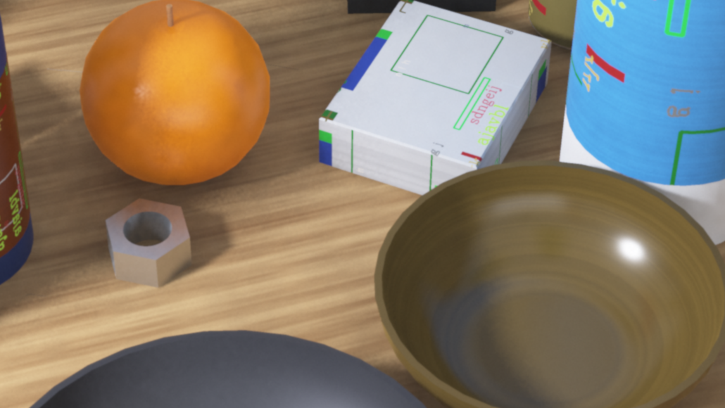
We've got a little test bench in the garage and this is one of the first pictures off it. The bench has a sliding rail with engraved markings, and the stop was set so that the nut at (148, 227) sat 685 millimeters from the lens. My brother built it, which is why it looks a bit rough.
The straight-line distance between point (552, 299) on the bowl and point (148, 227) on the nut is 139 millimeters.
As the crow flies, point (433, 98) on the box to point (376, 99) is 20 millimeters.
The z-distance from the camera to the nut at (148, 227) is 685 millimeters.
